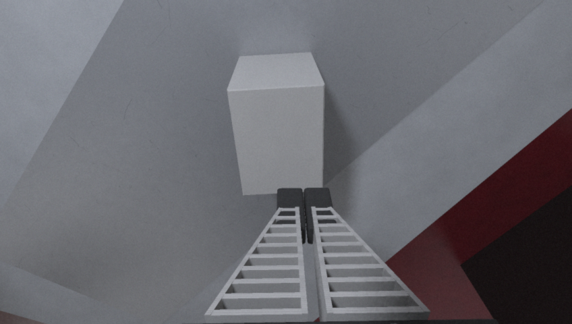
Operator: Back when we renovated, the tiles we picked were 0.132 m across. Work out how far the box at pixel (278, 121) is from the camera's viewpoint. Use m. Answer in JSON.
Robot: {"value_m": 0.185}
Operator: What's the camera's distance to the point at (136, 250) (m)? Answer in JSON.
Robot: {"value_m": 0.347}
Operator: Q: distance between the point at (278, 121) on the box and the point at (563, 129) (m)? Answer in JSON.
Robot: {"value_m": 1.557}
